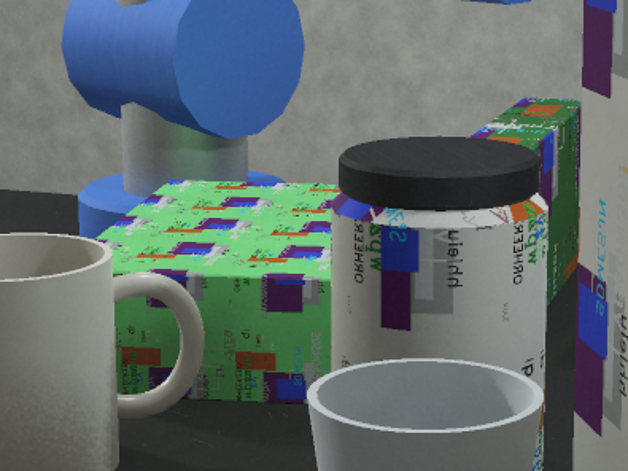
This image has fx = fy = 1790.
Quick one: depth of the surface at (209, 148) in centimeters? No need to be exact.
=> approx. 107 centimeters
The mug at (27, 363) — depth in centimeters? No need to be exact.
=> approx. 69 centimeters
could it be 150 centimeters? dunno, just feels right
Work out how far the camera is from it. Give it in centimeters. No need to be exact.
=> approx. 69 centimeters
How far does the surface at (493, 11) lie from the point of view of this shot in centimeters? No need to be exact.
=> approx. 342 centimeters
